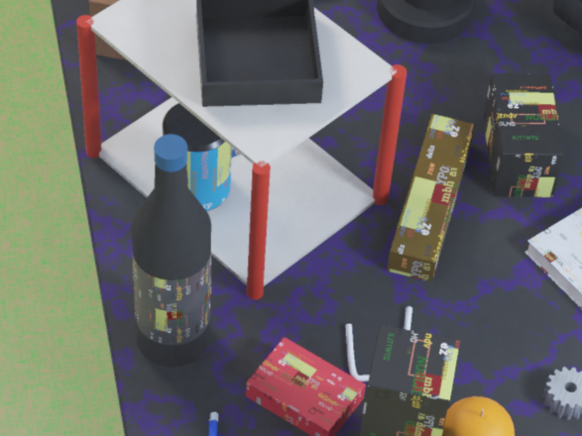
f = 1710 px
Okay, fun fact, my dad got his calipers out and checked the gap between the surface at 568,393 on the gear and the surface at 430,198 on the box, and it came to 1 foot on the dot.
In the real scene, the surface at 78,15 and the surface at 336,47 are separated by 1.6 feet, point to point.
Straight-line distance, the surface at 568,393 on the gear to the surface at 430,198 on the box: 1 foot.
